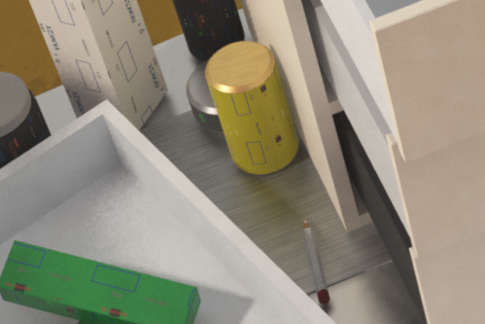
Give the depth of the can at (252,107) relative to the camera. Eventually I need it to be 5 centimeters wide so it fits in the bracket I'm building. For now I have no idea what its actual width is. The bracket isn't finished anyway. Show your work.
Actual span ≈ 6.3 cm
Endpoints: (220, 118), (284, 97)
Span in pixels = sqrt((284 - 220)^2 + (118 - 97)^2) = 67 px
Focal length ≈ 1870 px
Depth = focal length * actual span / span in pixels = 1870 * 6.3 / 67 = 175.8 cm
